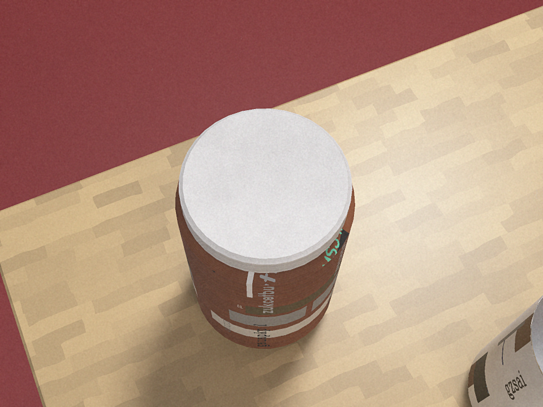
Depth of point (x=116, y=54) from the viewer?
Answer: 1.54m
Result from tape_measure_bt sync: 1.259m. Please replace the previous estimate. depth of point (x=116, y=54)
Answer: 1.259m
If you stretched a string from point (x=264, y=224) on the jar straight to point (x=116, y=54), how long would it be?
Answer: 1.055m
